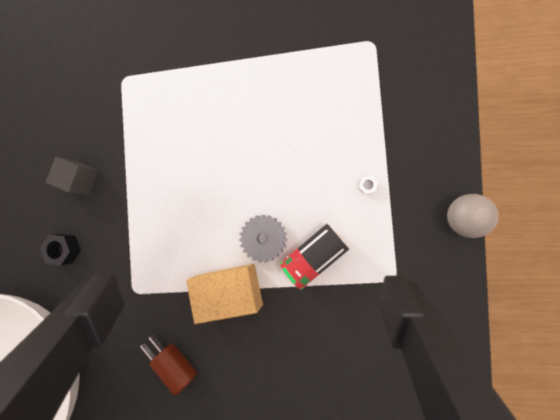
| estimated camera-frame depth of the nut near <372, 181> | 31.4 cm |
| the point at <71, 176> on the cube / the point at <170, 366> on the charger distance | 22.1 cm |
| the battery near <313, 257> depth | 29.2 cm |
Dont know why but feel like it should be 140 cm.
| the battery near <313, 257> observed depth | 29.2 cm |
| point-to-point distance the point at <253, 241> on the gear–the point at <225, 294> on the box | 5.9 cm |
